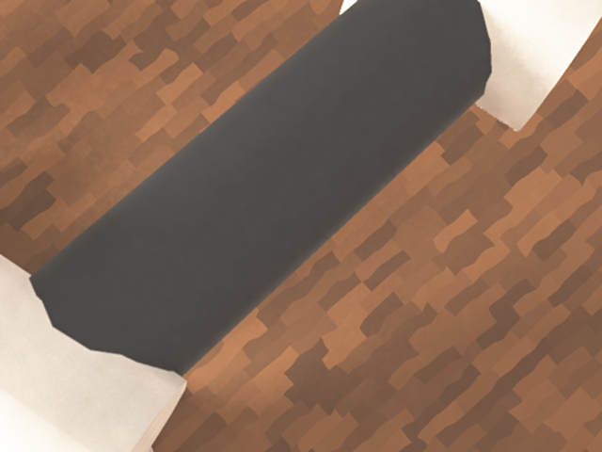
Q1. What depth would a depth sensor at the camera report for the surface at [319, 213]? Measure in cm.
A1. ~56 centimetres

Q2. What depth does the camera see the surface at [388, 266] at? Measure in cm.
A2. ~87.8 centimetres

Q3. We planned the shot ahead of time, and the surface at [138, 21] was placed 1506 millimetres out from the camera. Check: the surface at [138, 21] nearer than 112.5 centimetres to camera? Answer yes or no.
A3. no

